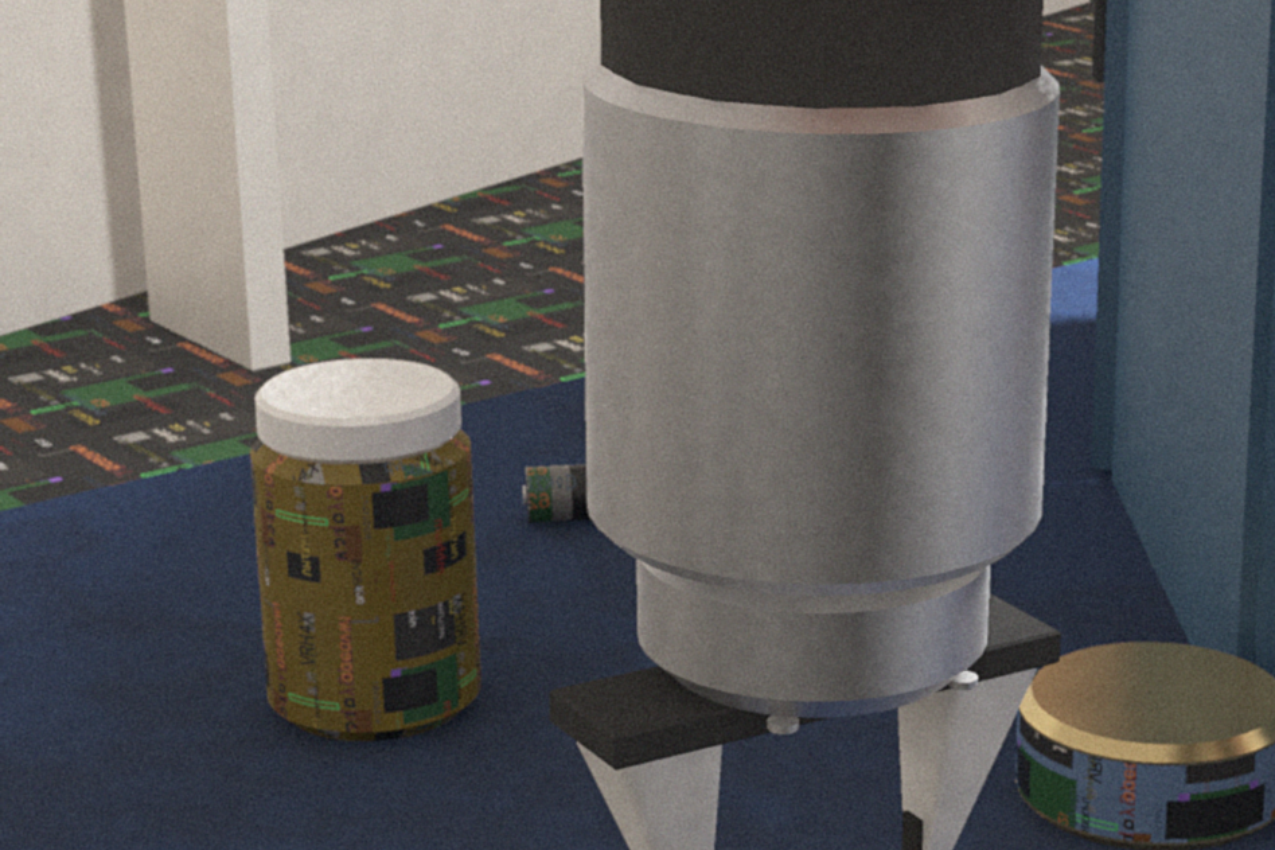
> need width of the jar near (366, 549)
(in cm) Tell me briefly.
Around 6.7 cm, I'd say.
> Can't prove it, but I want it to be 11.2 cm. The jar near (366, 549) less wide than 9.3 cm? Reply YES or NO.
YES
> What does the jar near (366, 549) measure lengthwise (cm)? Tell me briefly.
About 12.2 cm.
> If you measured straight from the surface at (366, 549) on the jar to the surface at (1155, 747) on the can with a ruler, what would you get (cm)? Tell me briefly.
About 25.2 cm apart.
